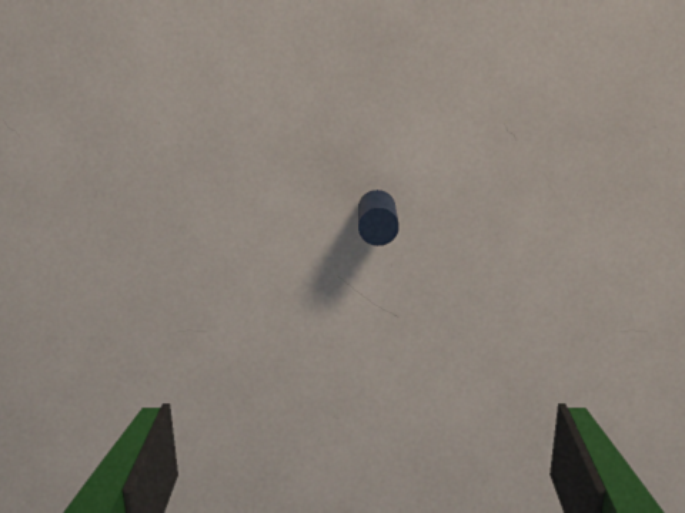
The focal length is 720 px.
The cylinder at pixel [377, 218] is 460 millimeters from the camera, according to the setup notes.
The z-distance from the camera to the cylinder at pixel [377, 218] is 460 millimeters.
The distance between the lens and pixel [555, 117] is 472 millimeters.
